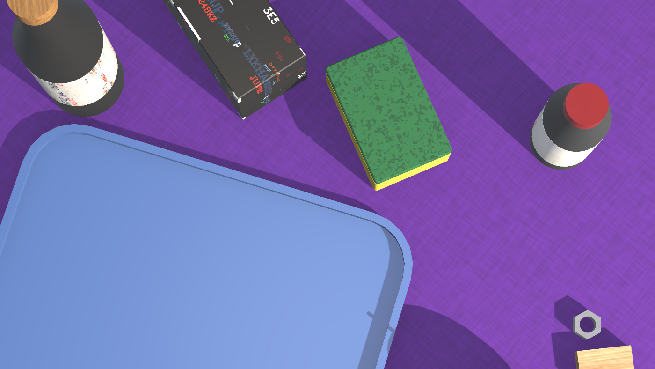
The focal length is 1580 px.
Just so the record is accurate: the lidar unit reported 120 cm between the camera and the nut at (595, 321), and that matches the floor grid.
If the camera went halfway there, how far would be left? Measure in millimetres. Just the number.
600
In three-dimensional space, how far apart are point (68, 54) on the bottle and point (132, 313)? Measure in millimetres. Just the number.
228
